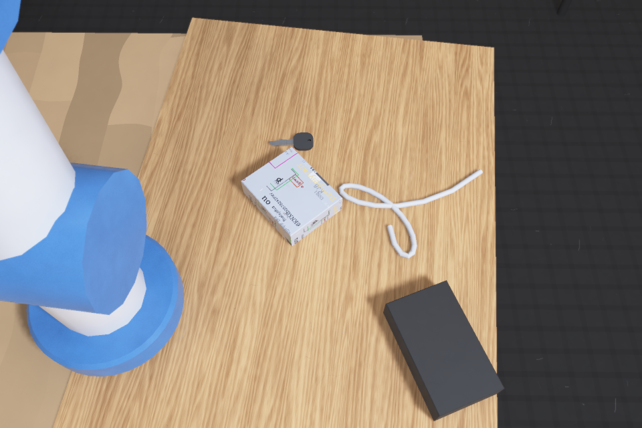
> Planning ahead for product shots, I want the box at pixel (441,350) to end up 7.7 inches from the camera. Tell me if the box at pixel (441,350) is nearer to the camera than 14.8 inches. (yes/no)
no
